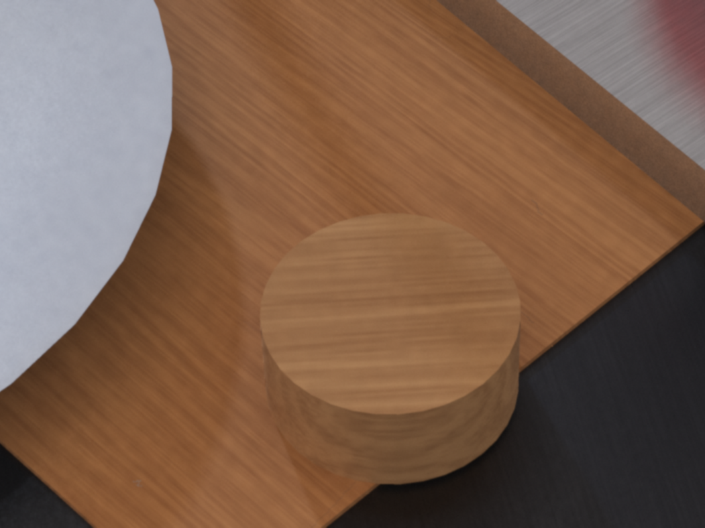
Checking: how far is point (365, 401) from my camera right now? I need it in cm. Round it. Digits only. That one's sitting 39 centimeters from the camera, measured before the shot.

39

